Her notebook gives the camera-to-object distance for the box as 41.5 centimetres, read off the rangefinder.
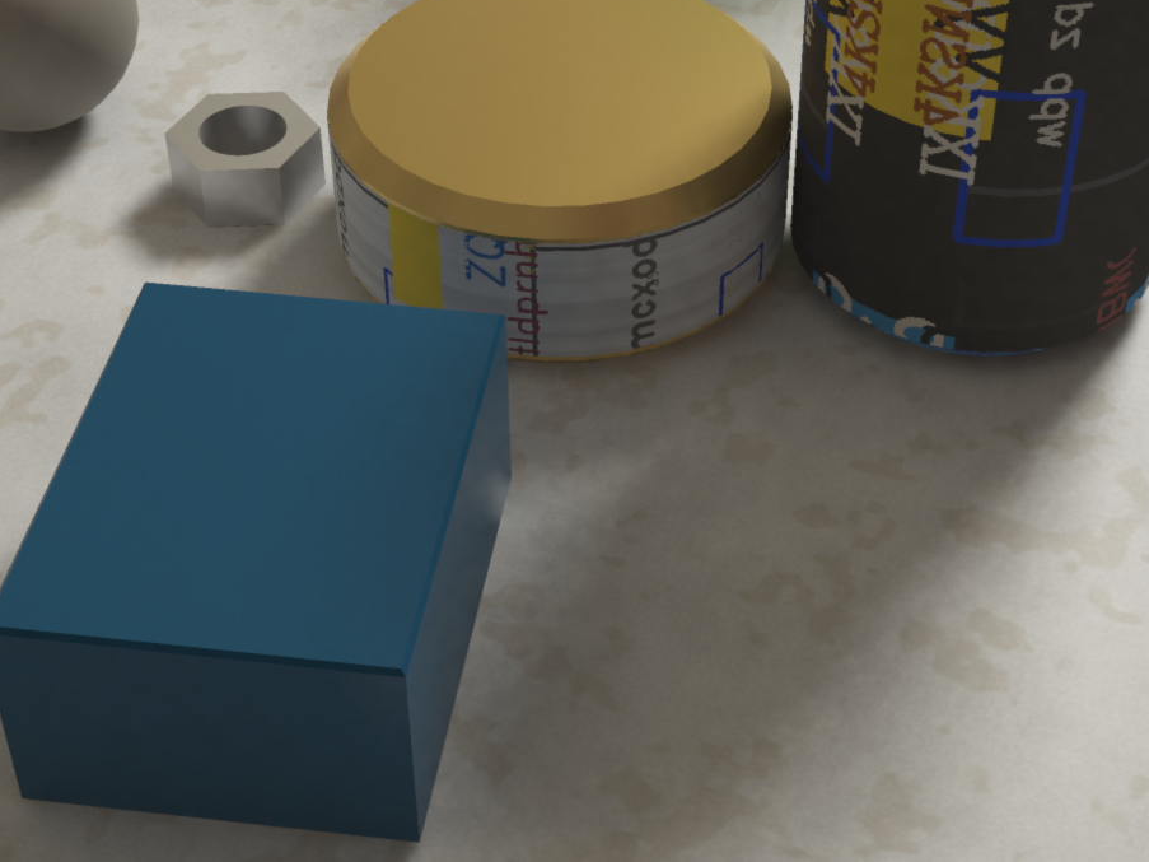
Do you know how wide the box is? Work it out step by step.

Depth ≈ 41.5 cm (your figure)
Edge pixels: (27, 530), (483, 581)
Apparent size = √((483 − 27)² + (581 − 530)²) = 459 px
Focal length ≈ 2280 px
Real size = depth × apparent size ÷ focal length = 41.5 × 459 ÷ 2280 = 8.4 cm
